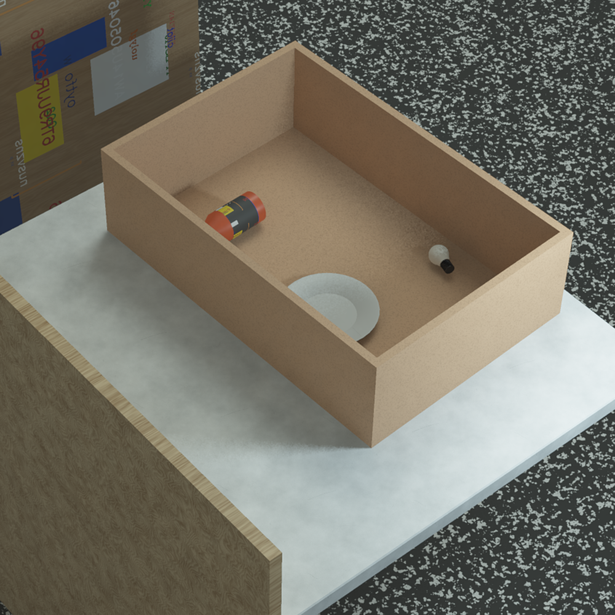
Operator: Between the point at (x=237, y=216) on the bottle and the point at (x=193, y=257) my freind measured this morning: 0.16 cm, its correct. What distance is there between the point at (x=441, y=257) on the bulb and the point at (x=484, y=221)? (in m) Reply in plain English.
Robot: Just about 0.09 meters.
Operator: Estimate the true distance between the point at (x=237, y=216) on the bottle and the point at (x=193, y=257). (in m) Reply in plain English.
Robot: Roughly 0.16 meters. The 0.16 cm figure must have the wrong number or unit.
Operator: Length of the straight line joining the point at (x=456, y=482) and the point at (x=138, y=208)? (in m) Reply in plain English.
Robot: Roughly 0.65 meters in a straight line.
